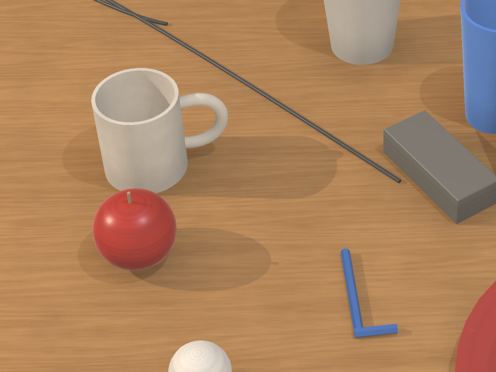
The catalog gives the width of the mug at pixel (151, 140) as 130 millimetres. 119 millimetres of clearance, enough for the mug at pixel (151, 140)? No.
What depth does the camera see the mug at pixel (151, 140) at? 1236 millimetres.
